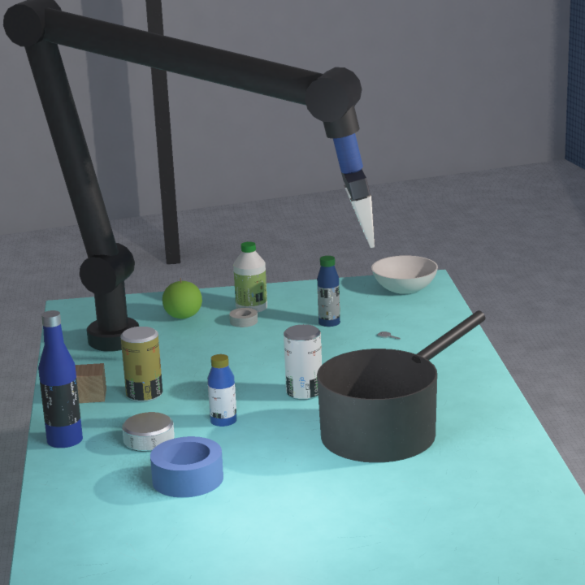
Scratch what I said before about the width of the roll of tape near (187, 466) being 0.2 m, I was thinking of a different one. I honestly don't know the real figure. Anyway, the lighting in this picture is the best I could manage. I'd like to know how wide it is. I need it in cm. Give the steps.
Distance from the camera ≈ 217.4 cm
Endpoints: (151, 470), (222, 463)
Span in pixels = √((222 − 151)² + (470 − 463)²) = 71 px
Focal length ≈ 1390 px
Physical span = distance from the camera × span in pixels ÷ focal length = 217.4 × 71 ÷ 1390 = 11.1 cm
